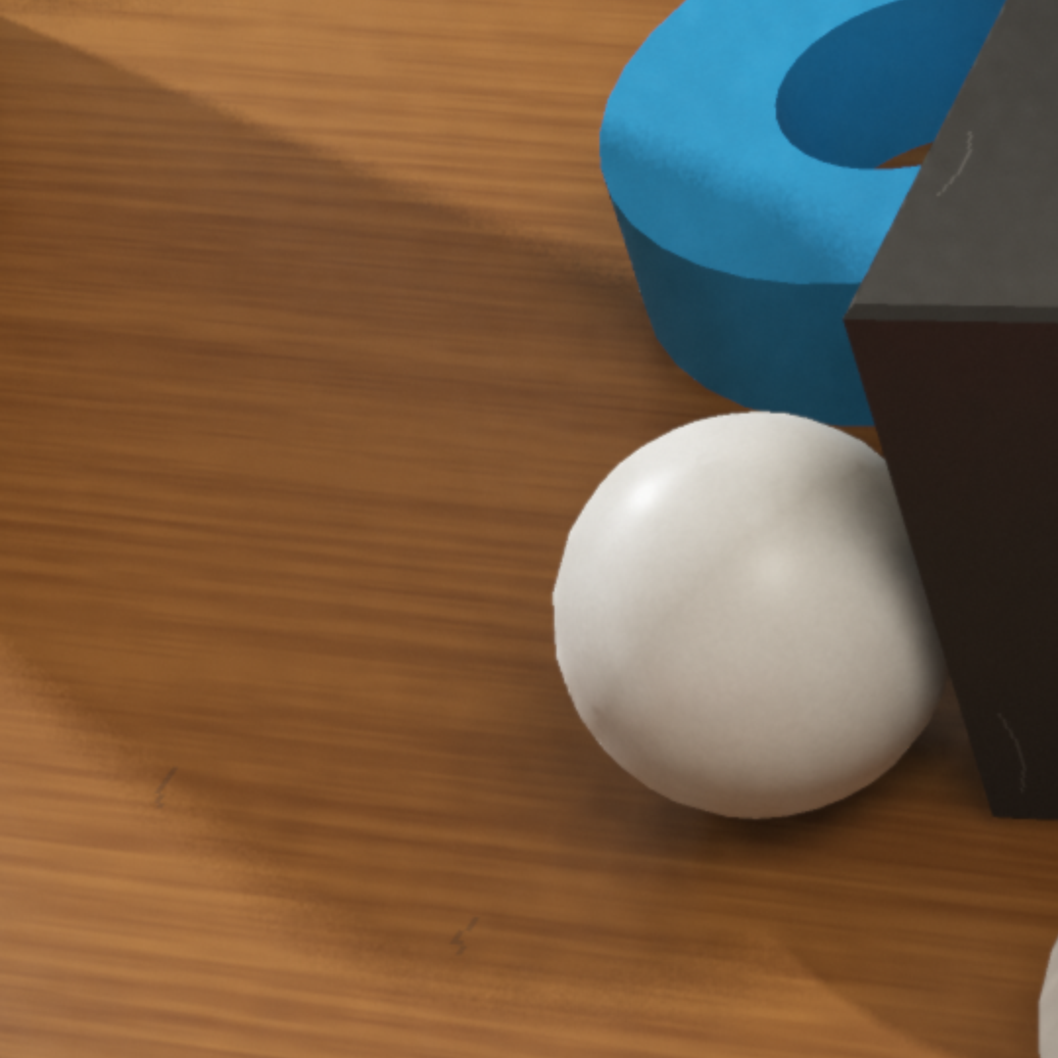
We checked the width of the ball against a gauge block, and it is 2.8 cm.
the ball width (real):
2.8 cm
